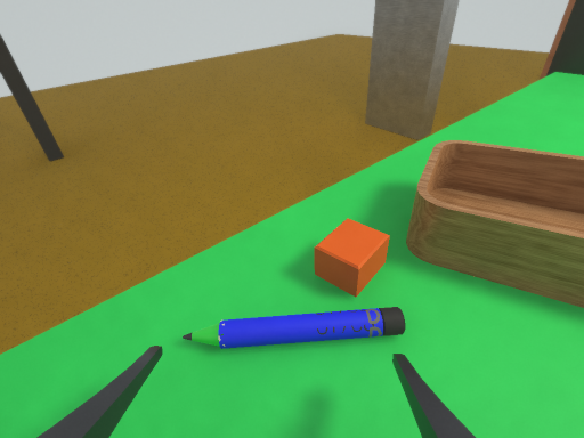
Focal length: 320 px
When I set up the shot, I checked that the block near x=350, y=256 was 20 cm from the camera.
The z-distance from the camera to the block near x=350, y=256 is 20 cm.
